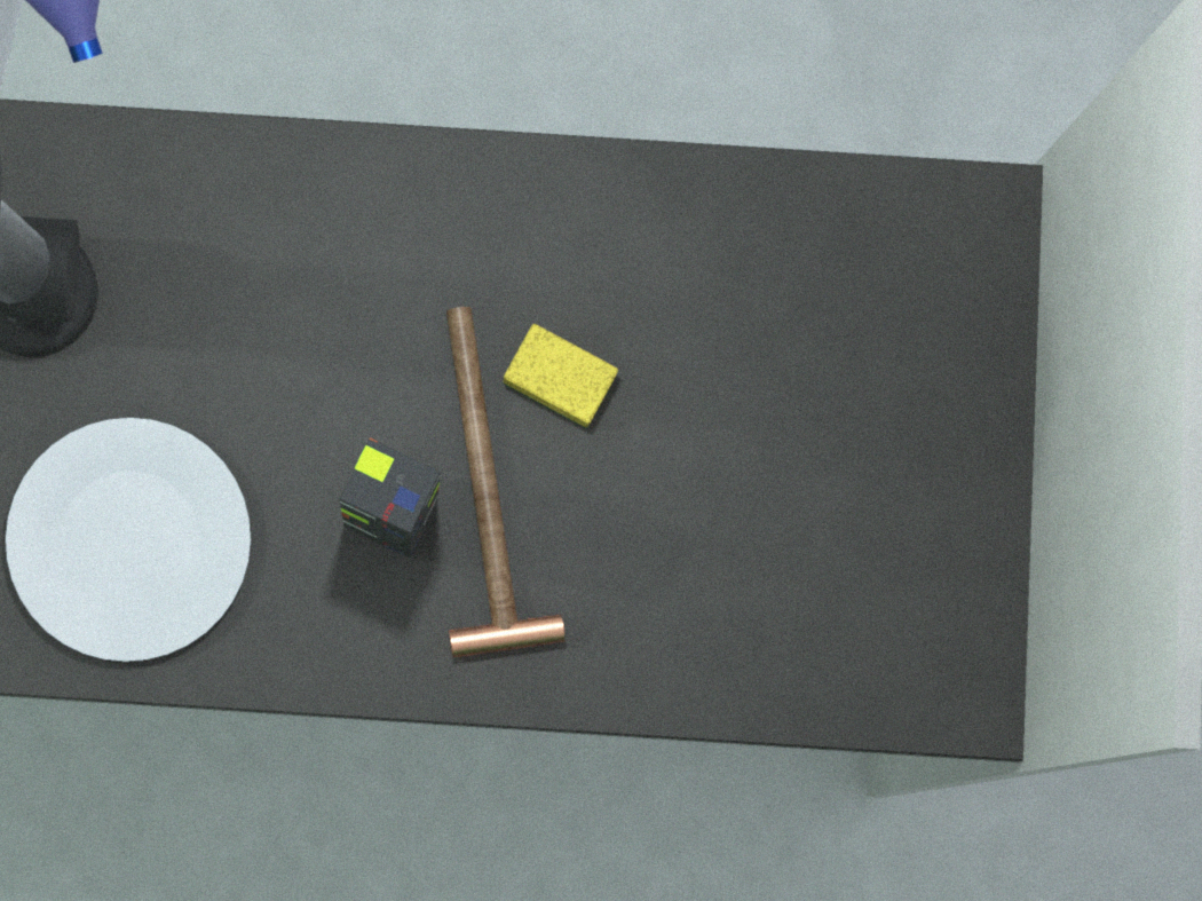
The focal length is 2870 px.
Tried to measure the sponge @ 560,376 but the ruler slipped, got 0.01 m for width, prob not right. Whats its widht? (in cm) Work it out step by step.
Depth ≈ 282.1 cm
Edge pixels: (544, 404), (575, 346)
Apparent size = √((575 − 544)² + (404 − 346)²) = 66 px
True size = depth × apparent size / focal length = 282.1 × 66 / 2870 = 6.5 cm
